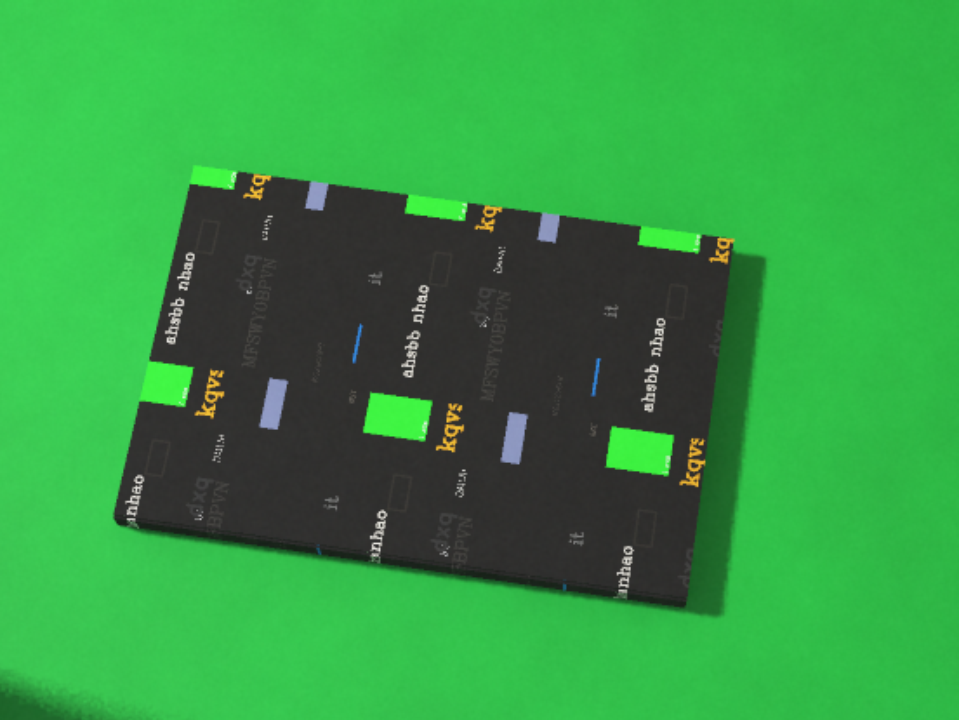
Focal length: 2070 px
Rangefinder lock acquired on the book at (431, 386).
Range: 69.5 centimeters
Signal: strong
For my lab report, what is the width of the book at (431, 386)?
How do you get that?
Distance ≈ 69.5 cm, as given
Opposite edges: (399, 565), (451, 200)
Apparent span = √((451 − 399)² + (565 − 200)²) = 369 px
Physical span = distance × apparent span / focal length = 69.5 × 369 / 2070 = 12.4 cm
